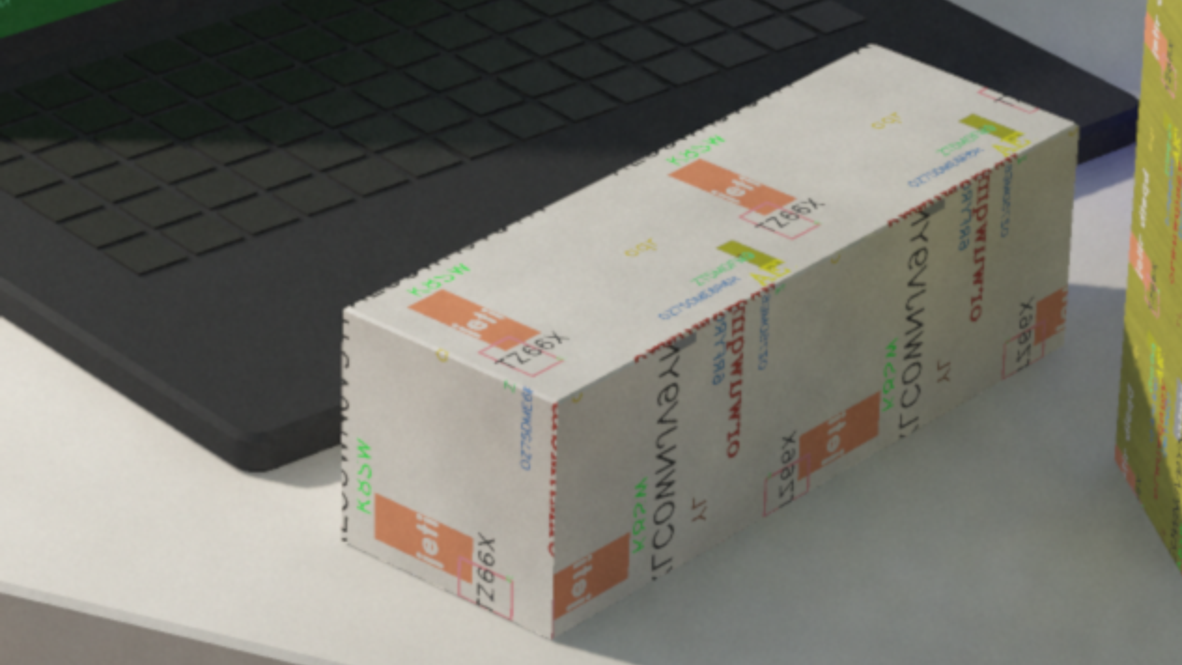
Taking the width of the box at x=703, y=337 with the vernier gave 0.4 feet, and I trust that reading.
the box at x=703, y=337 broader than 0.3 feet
Yes.
